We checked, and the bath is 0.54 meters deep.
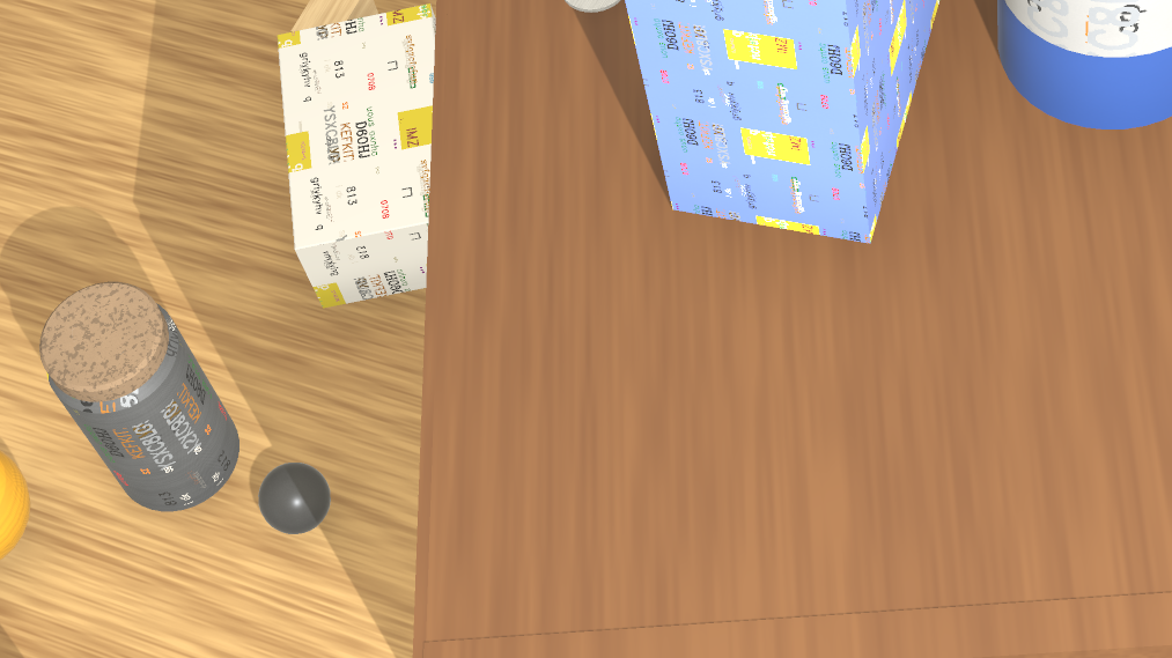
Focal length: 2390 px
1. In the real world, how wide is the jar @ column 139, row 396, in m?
0.07 meters
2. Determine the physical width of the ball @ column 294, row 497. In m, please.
0.04 meters
